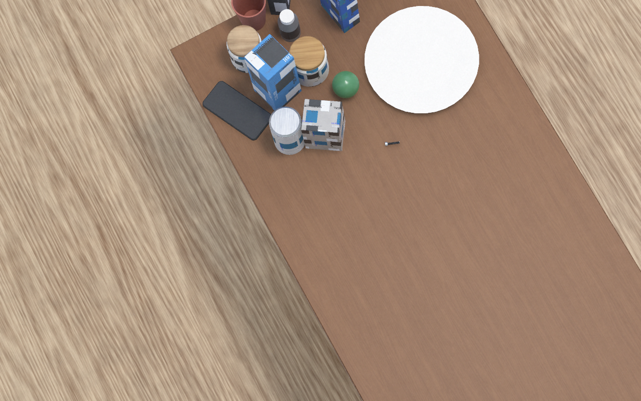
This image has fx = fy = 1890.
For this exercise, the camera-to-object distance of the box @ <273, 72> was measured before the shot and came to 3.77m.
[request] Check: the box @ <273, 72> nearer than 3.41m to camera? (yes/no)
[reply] No
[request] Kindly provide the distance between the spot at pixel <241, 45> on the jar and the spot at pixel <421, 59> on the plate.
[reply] 0.38m
